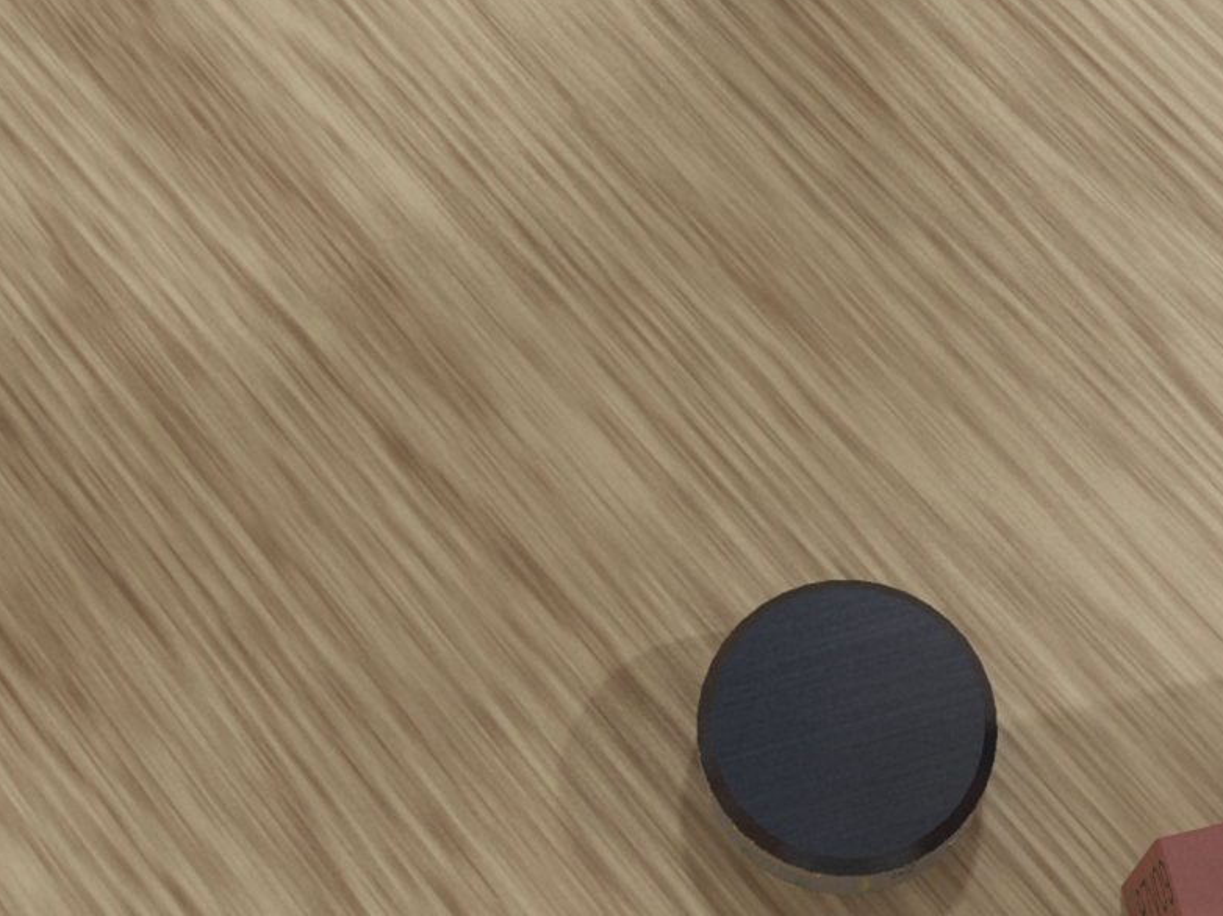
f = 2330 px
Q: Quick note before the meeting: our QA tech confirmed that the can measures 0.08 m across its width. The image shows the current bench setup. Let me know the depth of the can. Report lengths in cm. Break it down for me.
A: Actual size ≈ 8.0 cm, as given
Edges: (696, 737), (997, 737)
Size in pixels = 997 - 696 = 301 px
Depth = focal length · actual size / size in pixels = 2330 · 8.0 / 301 = 61.9 cm
